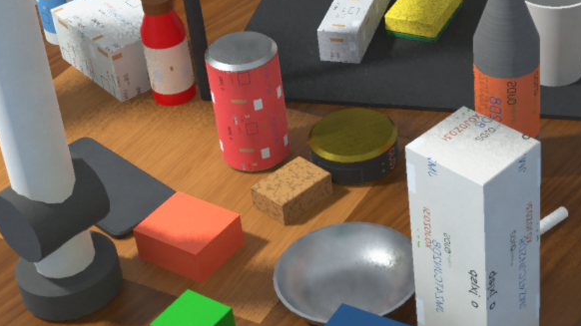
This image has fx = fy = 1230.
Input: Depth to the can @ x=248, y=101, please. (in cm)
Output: ~112.3 cm
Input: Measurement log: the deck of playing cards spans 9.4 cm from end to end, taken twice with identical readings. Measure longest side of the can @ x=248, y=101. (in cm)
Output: ~13.3 cm
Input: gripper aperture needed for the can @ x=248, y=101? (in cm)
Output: ~6.4 cm
